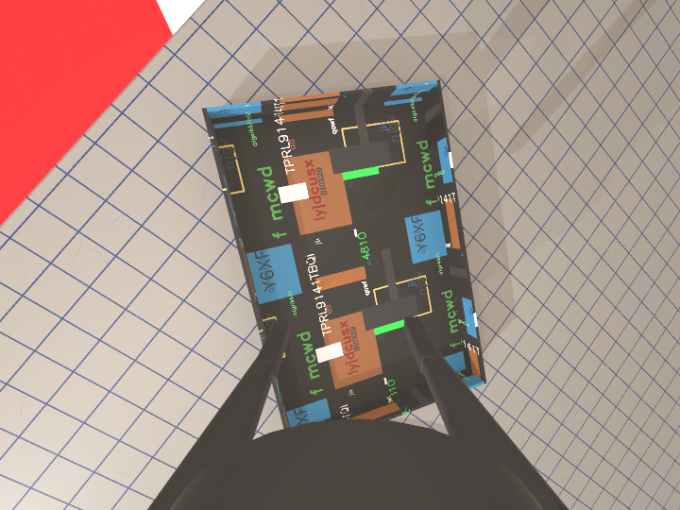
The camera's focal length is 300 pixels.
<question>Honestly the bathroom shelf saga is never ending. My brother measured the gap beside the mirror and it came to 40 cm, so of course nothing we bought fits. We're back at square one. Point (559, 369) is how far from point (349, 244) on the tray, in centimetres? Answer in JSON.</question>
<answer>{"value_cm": 22.8}</answer>
